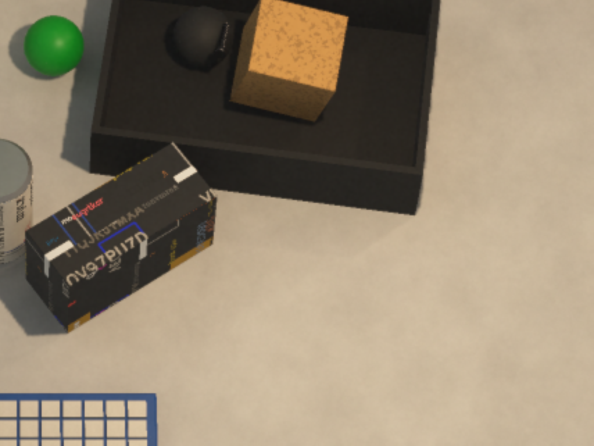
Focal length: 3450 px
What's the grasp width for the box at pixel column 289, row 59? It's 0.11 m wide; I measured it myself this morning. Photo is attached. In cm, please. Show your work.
Actual size = 11.0 cm (your figure)
So the width is 11.0 cm.
